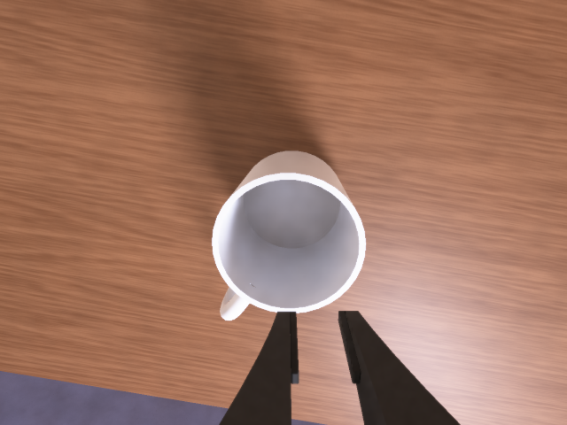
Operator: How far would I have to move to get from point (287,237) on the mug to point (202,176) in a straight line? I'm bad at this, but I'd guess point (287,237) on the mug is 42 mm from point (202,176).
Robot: About 76 mm, straight-line.
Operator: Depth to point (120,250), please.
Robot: It's roughly 246 mm from the lens.
